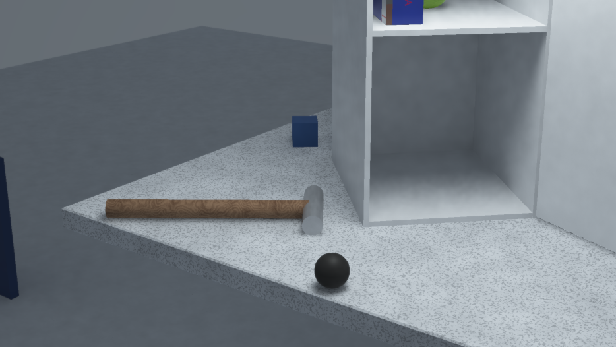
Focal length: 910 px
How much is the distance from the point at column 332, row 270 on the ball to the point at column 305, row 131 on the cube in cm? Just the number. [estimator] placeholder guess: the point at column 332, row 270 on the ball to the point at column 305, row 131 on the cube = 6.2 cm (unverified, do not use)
52.3
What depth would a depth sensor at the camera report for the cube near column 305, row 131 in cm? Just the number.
148.6
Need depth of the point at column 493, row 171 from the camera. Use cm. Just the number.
135.6
